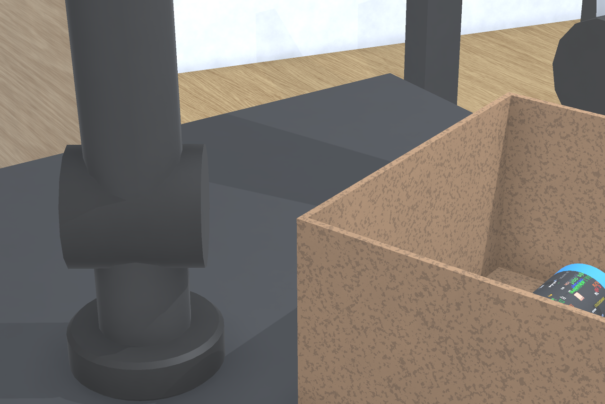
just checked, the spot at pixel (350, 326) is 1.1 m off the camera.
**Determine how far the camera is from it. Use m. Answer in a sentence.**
Measured from the camera, the spot at pixel (350, 326) is 1.1 m away.

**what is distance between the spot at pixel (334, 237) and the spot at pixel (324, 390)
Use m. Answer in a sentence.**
The segment joining the spot at pixel (334, 237) and the spot at pixel (324, 390) has a length of 0.157 m.

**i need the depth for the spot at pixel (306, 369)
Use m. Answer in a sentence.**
The distance from the camera to the spot at pixel (306, 369) is 1.153 m.

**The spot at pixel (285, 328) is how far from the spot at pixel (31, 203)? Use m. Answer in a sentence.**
In the real scene, the spot at pixel (31, 203) and the spot at pixel (285, 328) are separated by 0.432 m, point to point.

